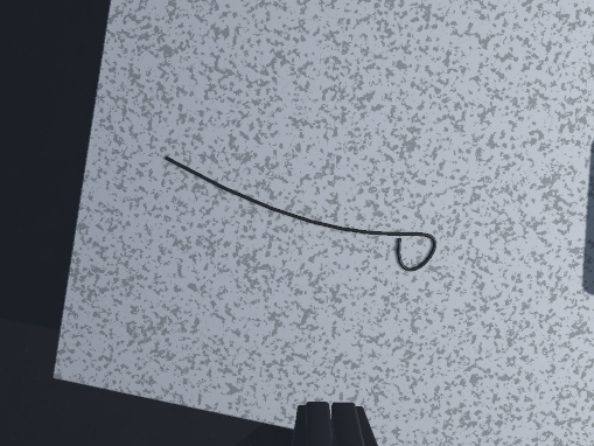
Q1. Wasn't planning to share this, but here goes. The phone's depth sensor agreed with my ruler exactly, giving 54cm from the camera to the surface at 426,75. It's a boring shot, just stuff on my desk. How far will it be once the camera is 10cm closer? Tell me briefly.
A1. That comes to 44cm.

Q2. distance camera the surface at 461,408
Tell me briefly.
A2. The distance from the camera to the surface at 461,408 is 58.2cm.

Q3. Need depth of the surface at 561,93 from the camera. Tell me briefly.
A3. The range from the camera to the surface at 561,93 is 53.7cm.

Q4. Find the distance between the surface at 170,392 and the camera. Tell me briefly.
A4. Relative to the camera, the surface at 170,392 sits at a depth of 59.3cm.

